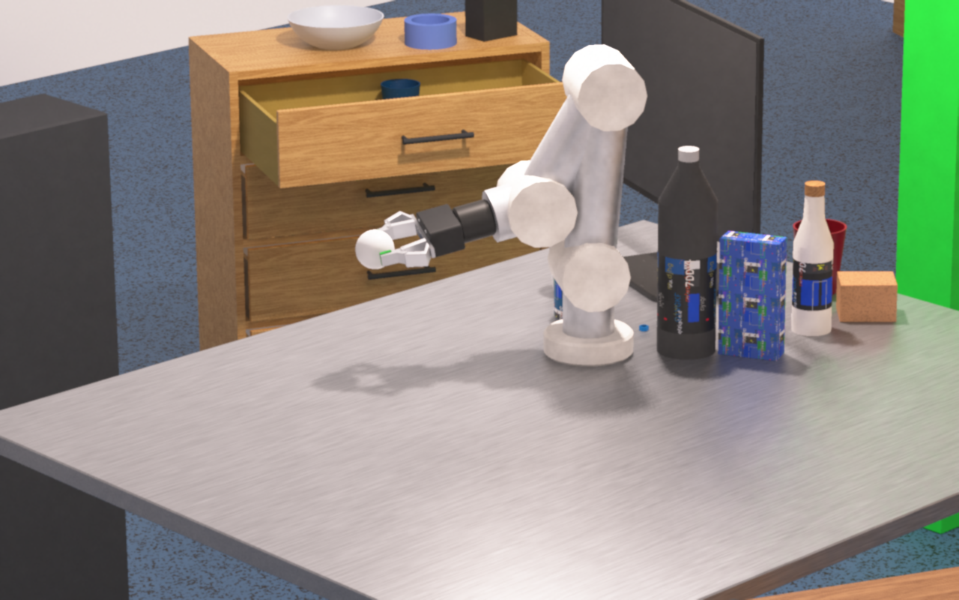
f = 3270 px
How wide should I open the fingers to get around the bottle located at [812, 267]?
about 0.2 feet

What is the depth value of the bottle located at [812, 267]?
about 16.1 feet

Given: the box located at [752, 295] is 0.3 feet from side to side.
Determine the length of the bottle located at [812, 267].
about 0.7 feet

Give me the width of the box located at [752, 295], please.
0.3 feet

